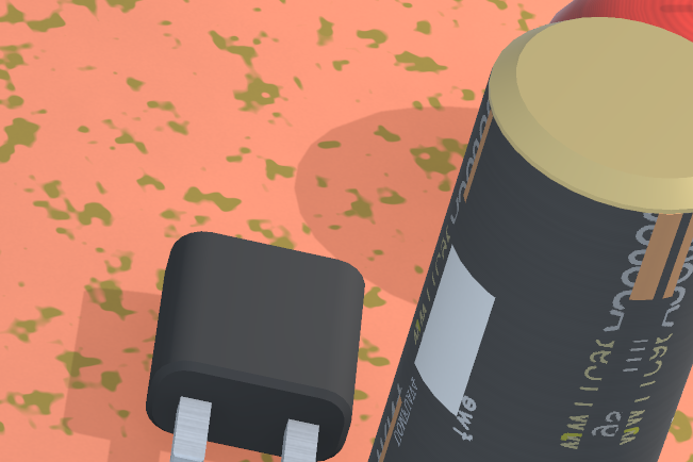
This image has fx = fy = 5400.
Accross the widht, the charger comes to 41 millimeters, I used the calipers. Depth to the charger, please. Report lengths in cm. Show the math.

Actual span = 4.1 cm (as stated)
Edge pixels: (155, 343), (354, 382)
Apparent span = √((354 - 155)² + (382 - 343)²) = 203 px
Depth = focal length × actual span / apparent span = 5400 × 4.1 / 203 = 109.1 cm
